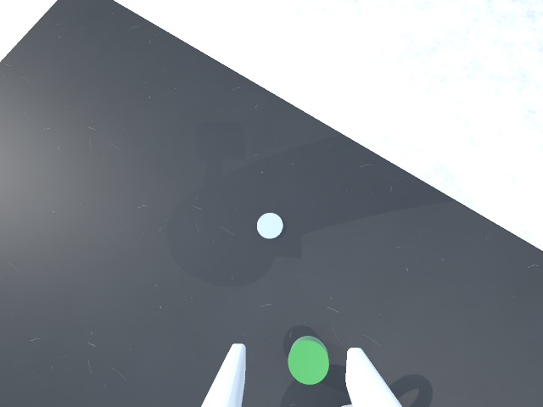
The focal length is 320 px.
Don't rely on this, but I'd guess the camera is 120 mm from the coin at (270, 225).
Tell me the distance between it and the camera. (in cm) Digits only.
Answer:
30.6
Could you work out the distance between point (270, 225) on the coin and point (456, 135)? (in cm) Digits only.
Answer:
107.4
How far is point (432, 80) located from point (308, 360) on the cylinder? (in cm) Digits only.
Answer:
123.3
